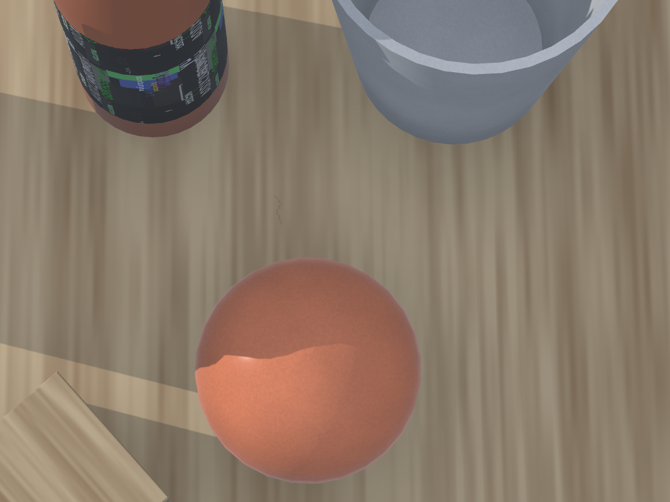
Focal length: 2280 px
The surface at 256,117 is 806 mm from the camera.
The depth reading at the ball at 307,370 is 710 mm.
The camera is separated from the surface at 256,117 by 806 mm.
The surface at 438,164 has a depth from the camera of 802 mm.
